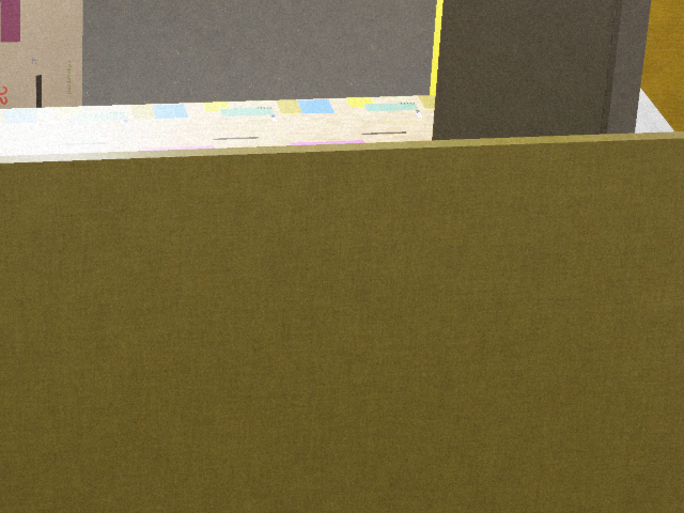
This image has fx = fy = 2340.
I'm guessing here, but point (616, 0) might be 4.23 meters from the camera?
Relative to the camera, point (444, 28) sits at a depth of 3.28 meters.
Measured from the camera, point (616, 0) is 3.16 meters away.
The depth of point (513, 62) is 3.25 meters.
